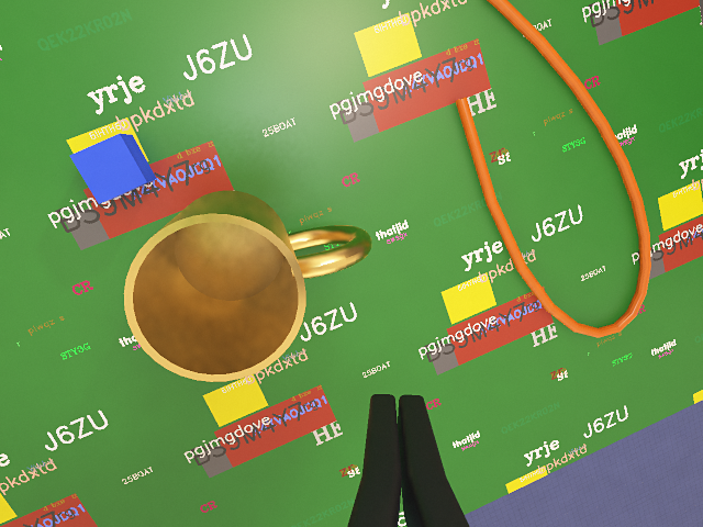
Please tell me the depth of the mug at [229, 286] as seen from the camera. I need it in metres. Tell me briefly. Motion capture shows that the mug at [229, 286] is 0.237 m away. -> 0.237 m from the camera.
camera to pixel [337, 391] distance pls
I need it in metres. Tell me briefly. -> 0.266 m from the camera.
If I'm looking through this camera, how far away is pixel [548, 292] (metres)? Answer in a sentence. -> The depth is 0.277 m.
